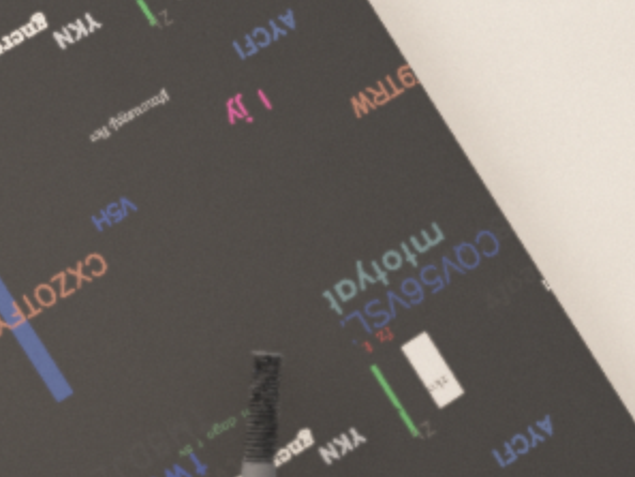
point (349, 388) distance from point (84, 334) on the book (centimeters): 5
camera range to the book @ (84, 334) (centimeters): 14
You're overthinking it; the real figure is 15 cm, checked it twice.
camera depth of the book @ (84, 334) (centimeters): 15
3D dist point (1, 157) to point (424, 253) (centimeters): 8
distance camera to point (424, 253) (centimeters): 15
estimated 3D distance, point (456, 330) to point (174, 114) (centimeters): 7
